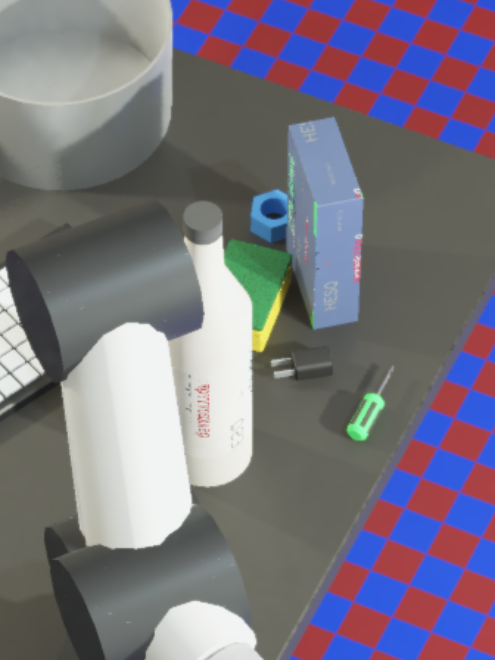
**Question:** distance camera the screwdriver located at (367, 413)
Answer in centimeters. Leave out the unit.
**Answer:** 289

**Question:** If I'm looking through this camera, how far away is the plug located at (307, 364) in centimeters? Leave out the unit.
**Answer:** 292

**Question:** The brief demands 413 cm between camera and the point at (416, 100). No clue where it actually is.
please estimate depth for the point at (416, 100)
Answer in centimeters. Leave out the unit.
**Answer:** 394

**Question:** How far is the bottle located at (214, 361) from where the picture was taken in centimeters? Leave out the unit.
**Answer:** 273

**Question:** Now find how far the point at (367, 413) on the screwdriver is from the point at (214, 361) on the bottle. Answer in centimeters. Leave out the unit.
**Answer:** 20

